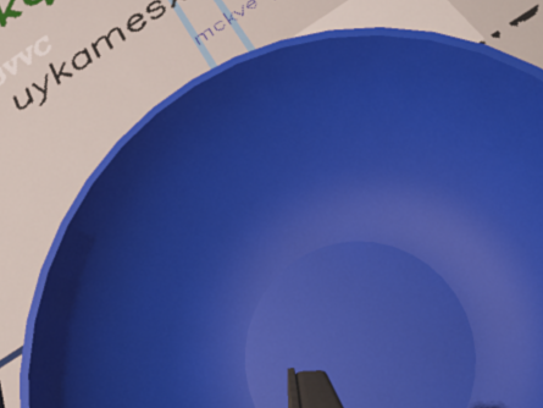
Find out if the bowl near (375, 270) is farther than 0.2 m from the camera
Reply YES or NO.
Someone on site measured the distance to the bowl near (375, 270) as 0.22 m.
YES
